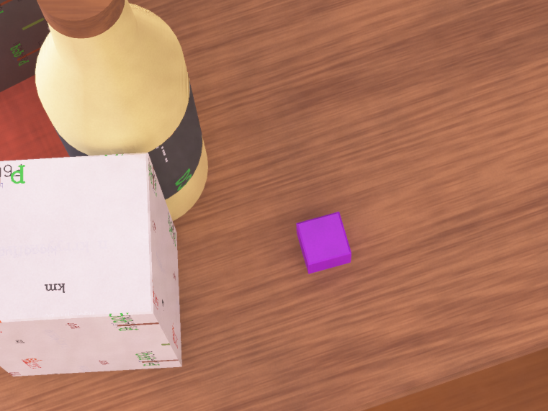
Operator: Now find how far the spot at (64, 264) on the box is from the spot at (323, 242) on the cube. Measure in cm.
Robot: 15.8cm
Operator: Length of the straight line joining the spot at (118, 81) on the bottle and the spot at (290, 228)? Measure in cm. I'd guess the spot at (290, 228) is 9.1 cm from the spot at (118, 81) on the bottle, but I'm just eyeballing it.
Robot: 18.4cm
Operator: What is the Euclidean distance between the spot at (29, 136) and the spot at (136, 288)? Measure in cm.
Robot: 18.4cm
